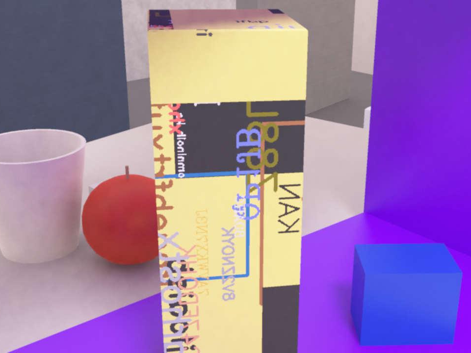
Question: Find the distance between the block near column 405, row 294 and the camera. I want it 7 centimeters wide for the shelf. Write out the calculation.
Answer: Real span ≈ 6.5 cm
Endpoints: (351, 295), (459, 294)
Apparent span = √((459 - 351)² + (295 - 294)²) = 108 px
Focal length ≈ 670 px
Depth = focal length × real span / apparent span = 670 × 6.5 / 108 = 40.3 cm
